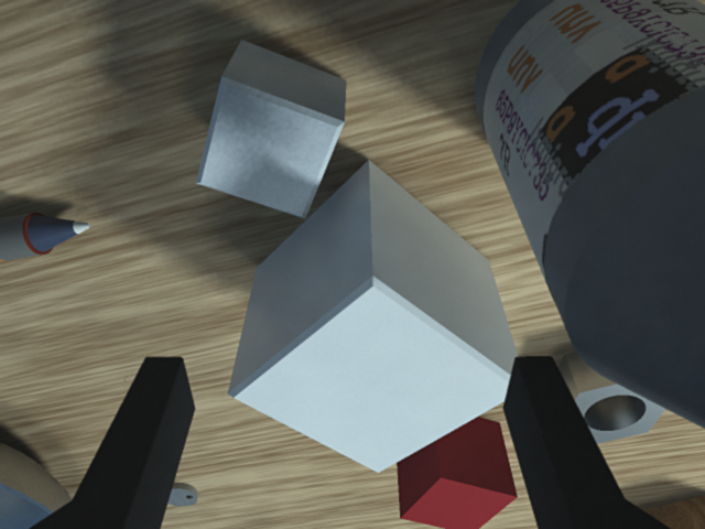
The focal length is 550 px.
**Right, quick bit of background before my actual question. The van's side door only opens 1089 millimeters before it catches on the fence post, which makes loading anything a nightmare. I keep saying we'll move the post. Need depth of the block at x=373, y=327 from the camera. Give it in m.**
0.138 metres

